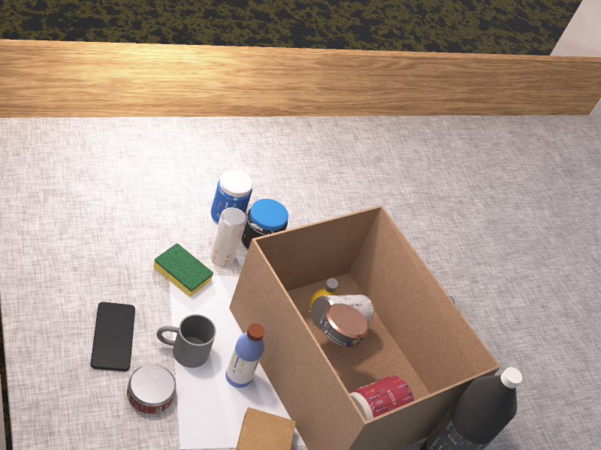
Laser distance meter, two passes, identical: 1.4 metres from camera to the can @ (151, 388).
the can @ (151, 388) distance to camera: 1.4 metres
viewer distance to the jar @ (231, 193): 1.7 metres
